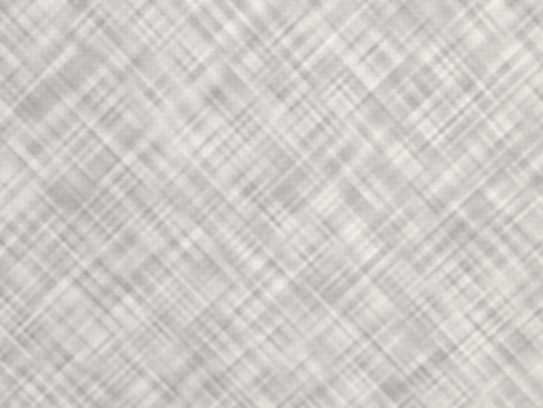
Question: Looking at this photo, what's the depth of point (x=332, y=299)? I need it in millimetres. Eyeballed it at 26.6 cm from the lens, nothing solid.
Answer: about 290 millimetres

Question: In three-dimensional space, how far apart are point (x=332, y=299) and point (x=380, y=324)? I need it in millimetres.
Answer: about 19 millimetres

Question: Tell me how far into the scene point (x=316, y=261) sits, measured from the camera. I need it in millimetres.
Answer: about 289 millimetres

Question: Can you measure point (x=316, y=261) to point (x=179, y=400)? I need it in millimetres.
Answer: about 69 millimetres

